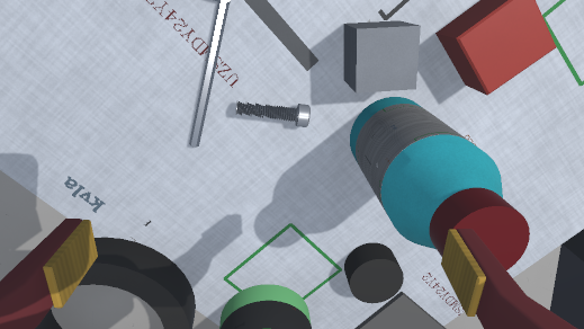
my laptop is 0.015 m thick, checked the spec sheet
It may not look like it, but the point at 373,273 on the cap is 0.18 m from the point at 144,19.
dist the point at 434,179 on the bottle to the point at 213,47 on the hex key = 0.115 m
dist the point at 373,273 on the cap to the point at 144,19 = 0.18 m
